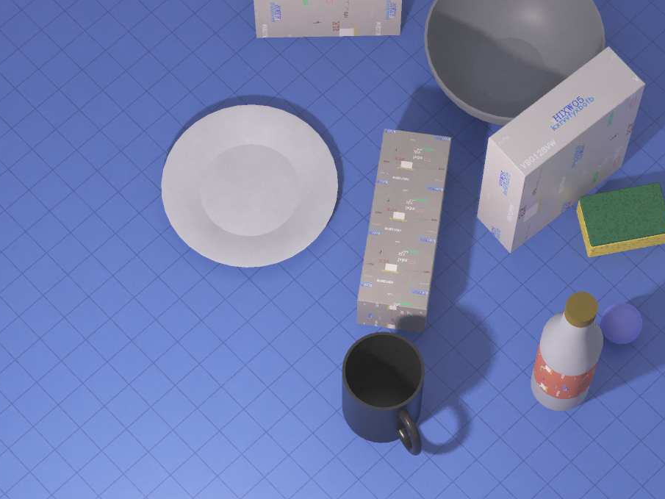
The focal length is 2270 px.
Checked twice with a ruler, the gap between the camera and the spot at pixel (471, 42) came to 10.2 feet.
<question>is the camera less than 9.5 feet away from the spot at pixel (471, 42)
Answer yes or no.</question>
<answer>No</answer>
